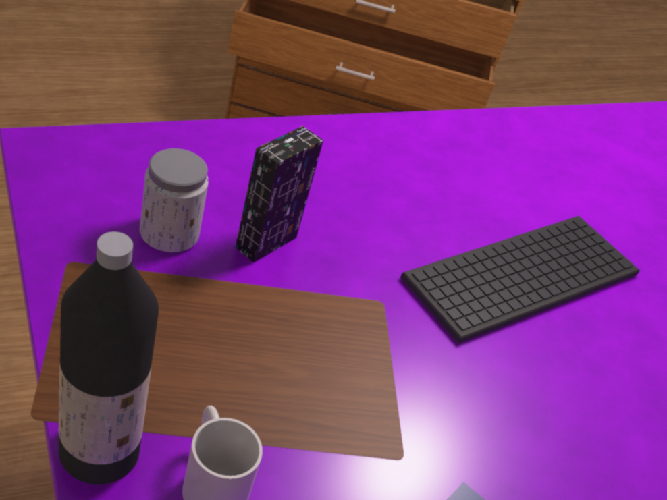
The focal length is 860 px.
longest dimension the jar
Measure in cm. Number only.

13.7

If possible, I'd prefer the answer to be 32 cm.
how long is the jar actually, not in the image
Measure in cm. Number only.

13.7

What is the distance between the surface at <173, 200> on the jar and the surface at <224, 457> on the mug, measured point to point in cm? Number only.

34.5

